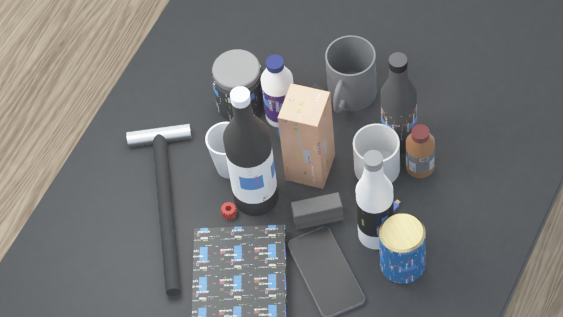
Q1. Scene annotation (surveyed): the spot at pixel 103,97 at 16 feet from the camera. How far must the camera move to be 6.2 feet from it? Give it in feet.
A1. 9.8 feet.

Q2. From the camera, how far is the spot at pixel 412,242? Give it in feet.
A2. About 11.2 feet.

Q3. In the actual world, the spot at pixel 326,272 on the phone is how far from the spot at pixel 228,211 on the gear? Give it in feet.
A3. About 0.9 feet.

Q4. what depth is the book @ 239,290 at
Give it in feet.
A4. About 11.5 feet.

